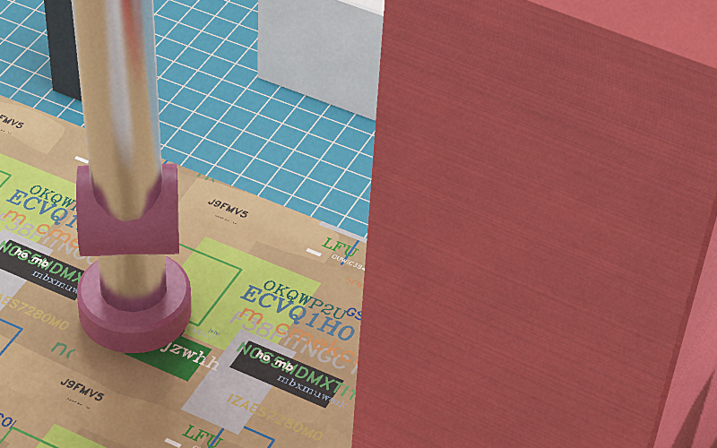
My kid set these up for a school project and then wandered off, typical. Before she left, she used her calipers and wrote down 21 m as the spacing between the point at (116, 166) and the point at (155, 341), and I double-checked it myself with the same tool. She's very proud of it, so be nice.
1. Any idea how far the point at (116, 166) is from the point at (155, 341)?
Roughly 21.2 cm. The 21 m figure must have the wrong number or unit.
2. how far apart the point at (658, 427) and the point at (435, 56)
That's roughly 28.1 cm.
